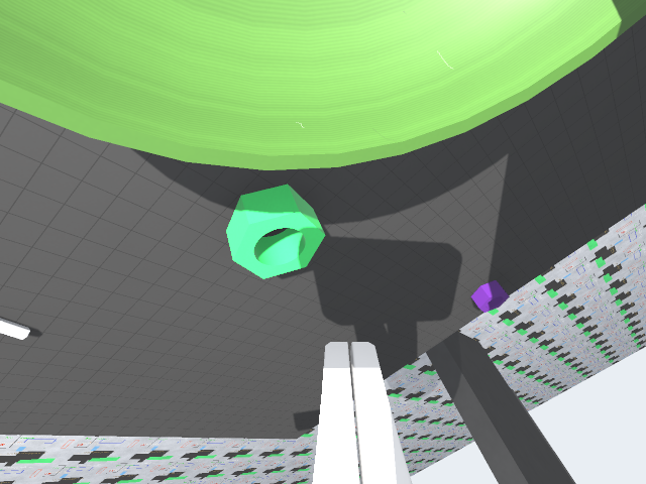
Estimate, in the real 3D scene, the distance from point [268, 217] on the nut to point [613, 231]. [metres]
1.977 metres
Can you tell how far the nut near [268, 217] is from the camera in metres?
0.112 metres
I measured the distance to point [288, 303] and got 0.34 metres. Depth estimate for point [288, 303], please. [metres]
0.34 metres
